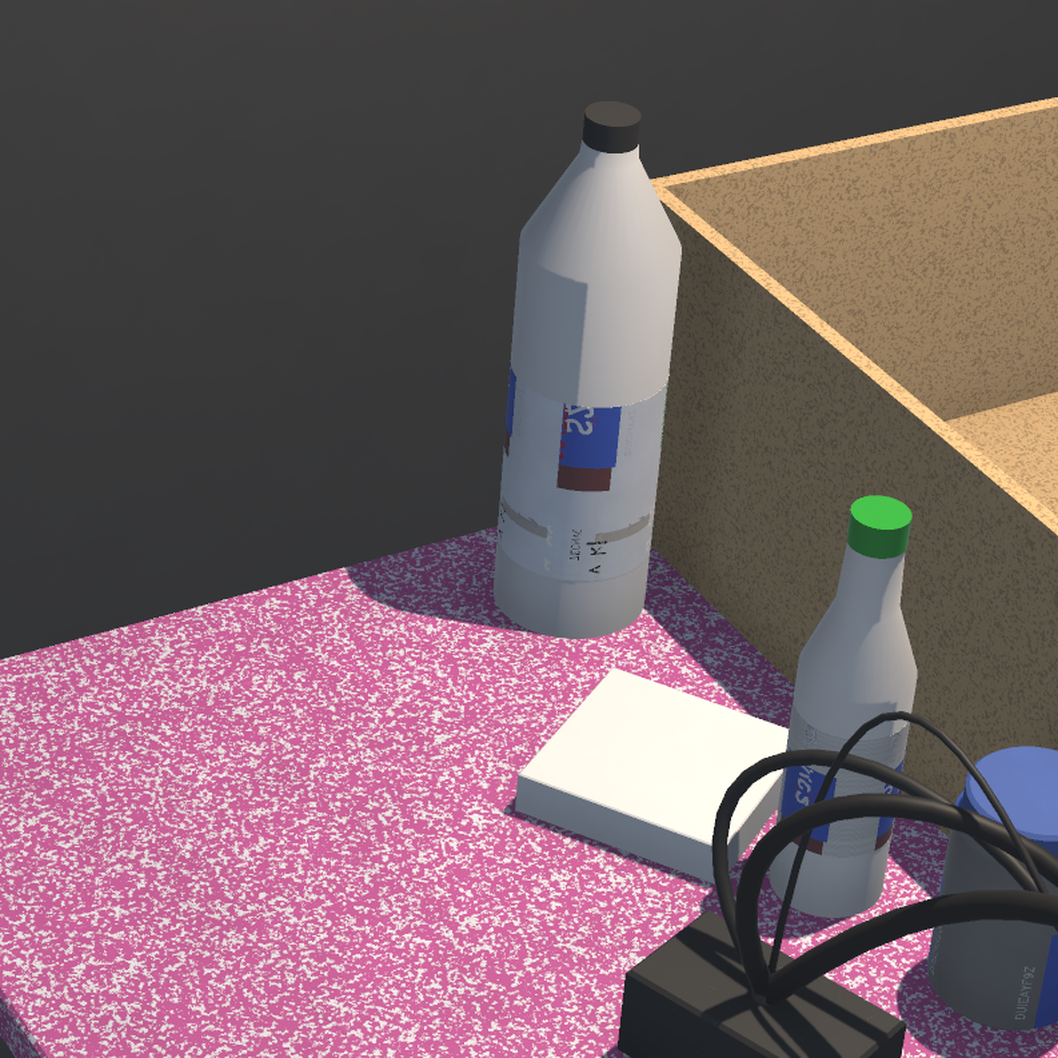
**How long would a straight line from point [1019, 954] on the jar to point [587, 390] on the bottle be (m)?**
0.4 m

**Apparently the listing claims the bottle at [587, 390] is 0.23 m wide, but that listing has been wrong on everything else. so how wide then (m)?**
0.09 m

